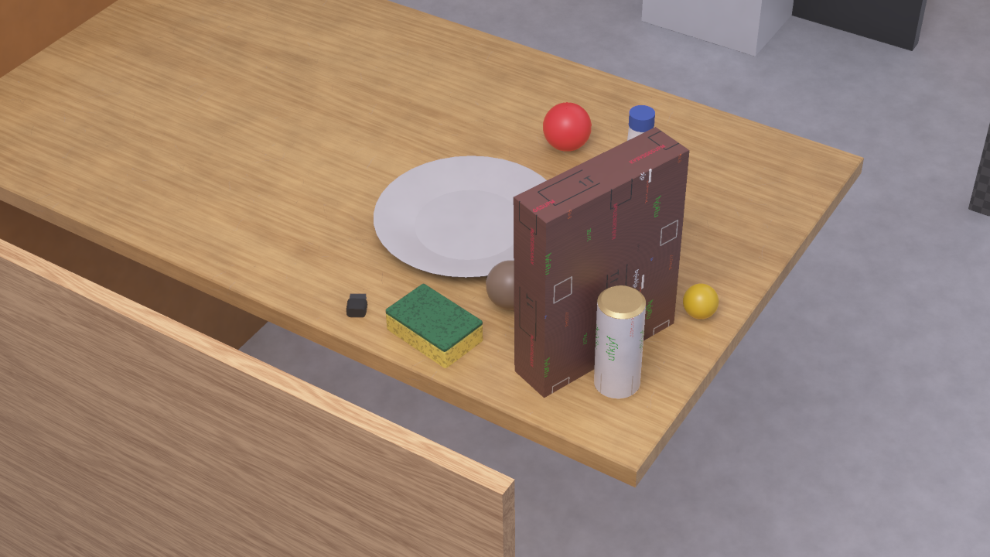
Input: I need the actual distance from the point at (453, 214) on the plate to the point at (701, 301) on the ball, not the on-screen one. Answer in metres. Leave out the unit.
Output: 0.36
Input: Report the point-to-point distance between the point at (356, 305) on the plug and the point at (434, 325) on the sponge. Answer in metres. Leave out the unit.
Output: 0.11
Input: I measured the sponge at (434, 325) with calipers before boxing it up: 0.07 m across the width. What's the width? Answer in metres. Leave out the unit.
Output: 0.07
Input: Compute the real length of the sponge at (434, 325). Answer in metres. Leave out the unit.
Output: 0.1
